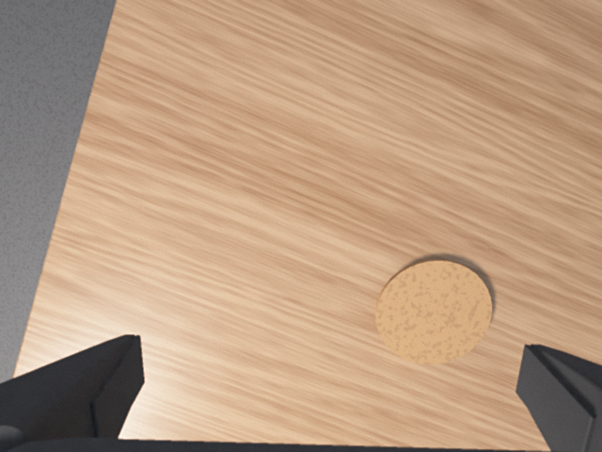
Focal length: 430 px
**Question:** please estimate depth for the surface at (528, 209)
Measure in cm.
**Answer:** Roughly 31.5 cm.

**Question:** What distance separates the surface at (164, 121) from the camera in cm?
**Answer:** Roughly 29.8 cm.

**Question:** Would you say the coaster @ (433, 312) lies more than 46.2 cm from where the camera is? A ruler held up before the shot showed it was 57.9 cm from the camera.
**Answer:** Yep.

